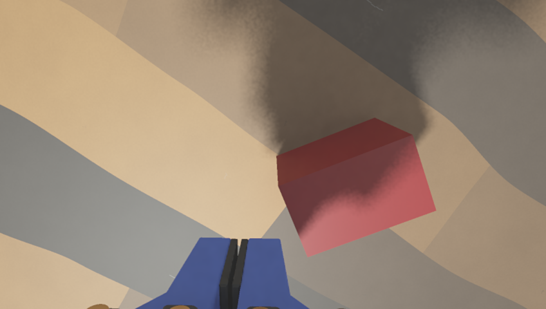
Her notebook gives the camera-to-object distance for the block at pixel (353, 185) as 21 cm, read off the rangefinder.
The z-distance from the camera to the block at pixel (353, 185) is 21 cm.
